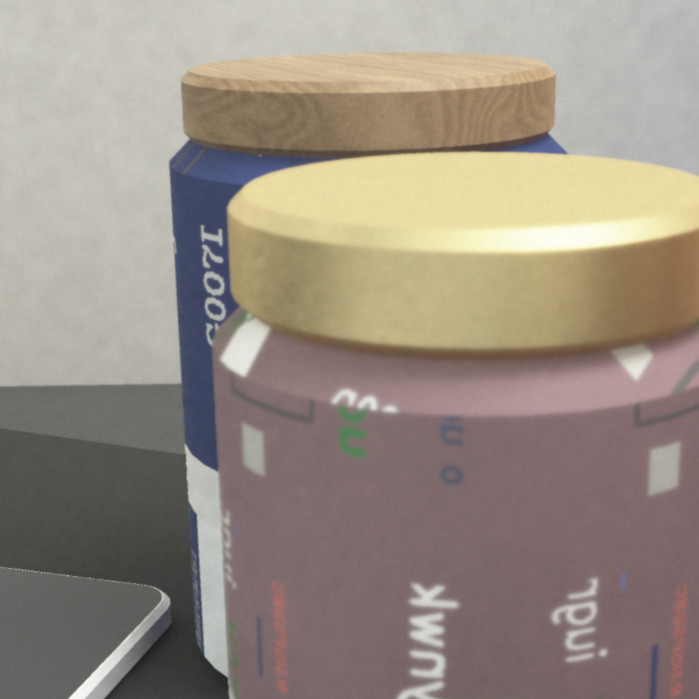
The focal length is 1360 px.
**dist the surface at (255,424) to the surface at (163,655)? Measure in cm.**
18.3

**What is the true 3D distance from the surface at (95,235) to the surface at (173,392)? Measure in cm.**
42.3

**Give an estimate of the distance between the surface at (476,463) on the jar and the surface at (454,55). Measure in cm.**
19.2

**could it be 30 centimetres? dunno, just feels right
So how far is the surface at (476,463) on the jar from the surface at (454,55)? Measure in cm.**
19.2

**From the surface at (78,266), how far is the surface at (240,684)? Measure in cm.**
320.6

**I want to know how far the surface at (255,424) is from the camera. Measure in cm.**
16.6

